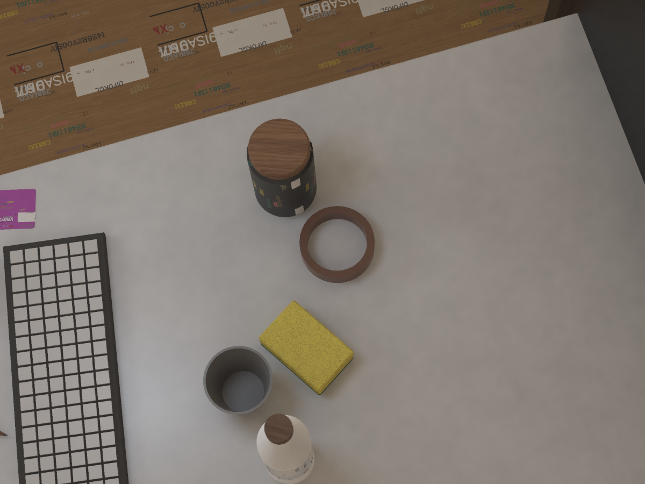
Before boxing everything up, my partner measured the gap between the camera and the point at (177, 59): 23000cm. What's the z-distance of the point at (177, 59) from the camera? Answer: It looks closer to 276cm, so I'd double-check that 23000cm.
